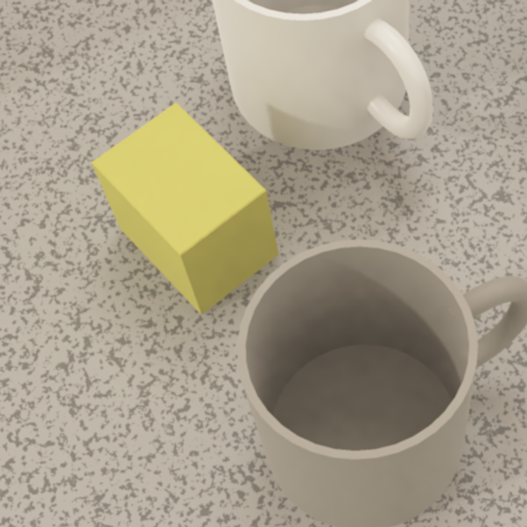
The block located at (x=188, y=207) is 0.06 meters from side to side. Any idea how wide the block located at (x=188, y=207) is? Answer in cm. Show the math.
Actual size = 6.0 cm, as given
No estimate is needed, so the answer is 6.0 cm.
